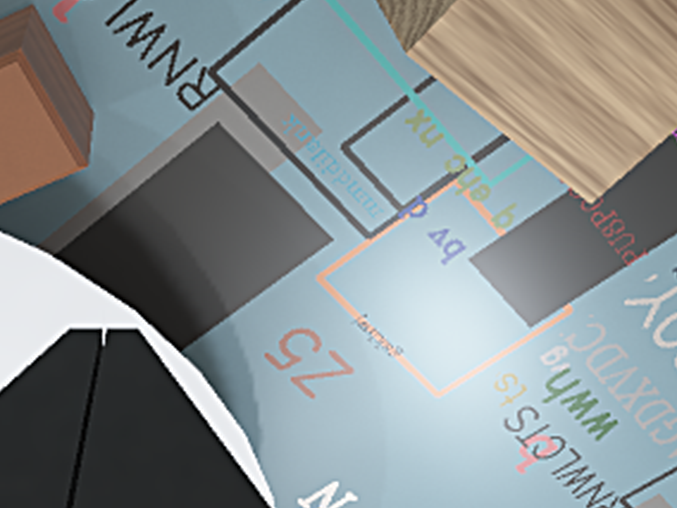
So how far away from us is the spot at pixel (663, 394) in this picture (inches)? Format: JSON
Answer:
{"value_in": 10.1}
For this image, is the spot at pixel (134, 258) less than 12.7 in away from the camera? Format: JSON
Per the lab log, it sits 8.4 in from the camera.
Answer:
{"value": true}
